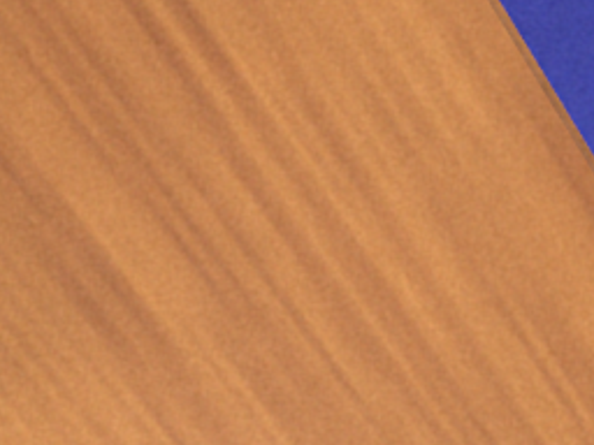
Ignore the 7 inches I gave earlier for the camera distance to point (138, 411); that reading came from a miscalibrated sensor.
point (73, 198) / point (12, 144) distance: 0.5 inches
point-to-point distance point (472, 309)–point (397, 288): 0.5 inches
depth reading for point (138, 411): 5.5 inches
